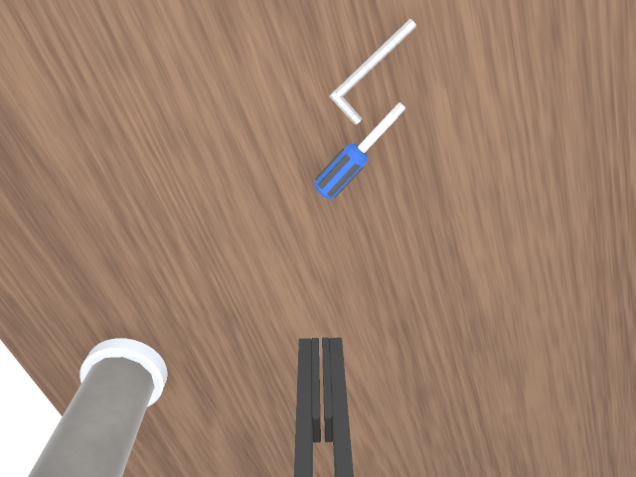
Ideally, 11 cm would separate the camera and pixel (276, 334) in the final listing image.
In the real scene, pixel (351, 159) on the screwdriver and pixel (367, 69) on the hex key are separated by 8 cm, point to point.
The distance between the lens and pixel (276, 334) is 53 cm.
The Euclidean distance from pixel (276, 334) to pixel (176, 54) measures 30 cm.
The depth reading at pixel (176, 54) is 40 cm.
